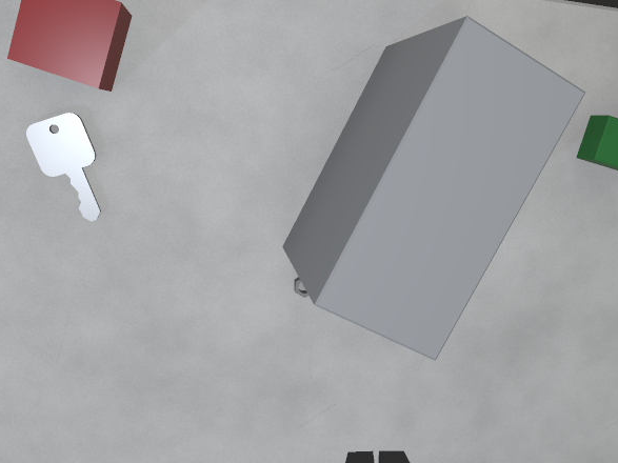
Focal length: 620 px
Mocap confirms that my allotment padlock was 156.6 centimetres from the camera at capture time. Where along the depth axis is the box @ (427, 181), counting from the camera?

20.8 centimetres.

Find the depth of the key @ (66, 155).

27.8 centimetres.

